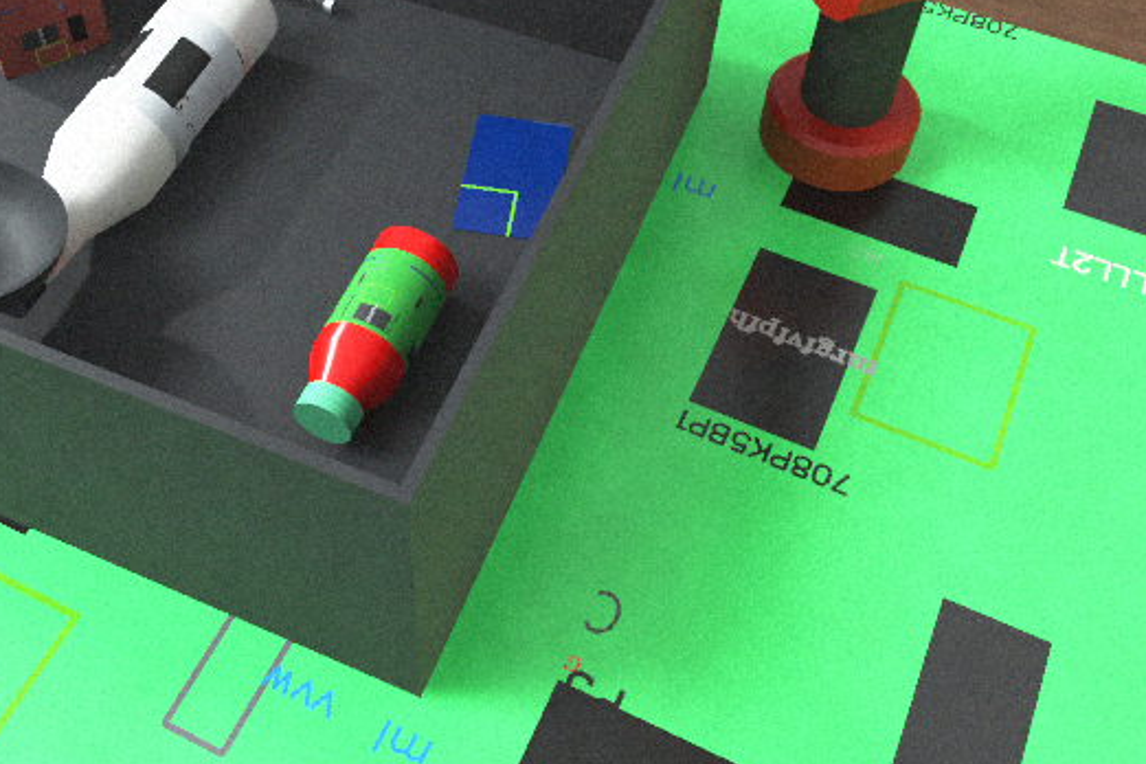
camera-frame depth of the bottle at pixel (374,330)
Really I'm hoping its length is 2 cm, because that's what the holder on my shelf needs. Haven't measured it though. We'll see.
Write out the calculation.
True size: about 11.2 cm
Edges: (314, 434), (431, 238)
Size in pixels = sqrt((431 - 314)^2 + (434 - 238)^2) = 228 px
Focal length: about 1420 px
Distance = focal length * true size / size in pixels = 1420 * 11.2 / 228 = 69.8 cm
